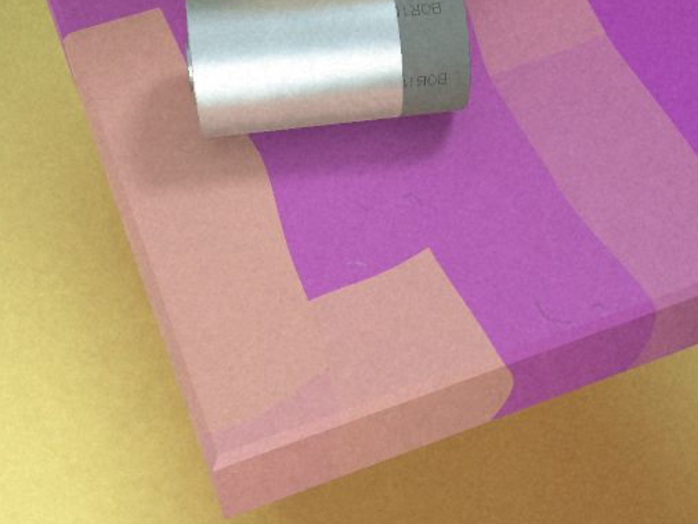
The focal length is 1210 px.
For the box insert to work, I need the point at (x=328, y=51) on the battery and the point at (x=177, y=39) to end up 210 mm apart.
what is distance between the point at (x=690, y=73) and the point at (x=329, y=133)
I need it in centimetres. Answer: 8.9 centimeters
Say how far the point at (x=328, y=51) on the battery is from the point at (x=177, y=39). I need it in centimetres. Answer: 5.7 centimeters
